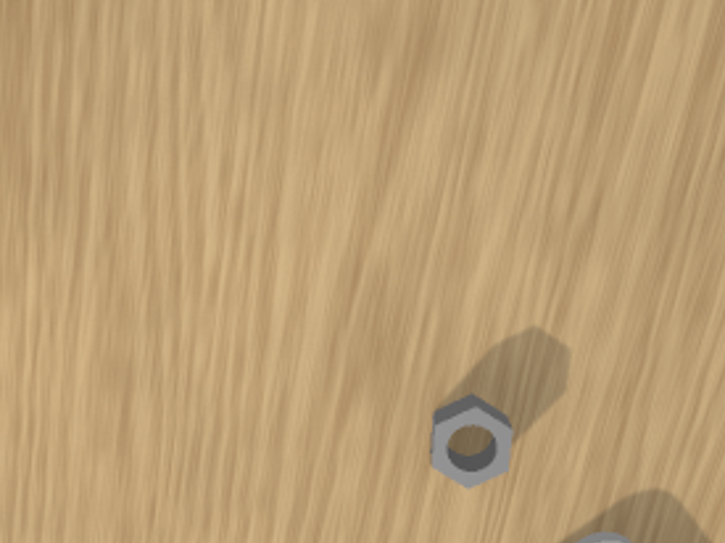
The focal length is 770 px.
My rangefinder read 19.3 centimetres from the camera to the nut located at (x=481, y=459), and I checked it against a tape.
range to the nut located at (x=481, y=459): 19.3 centimetres.
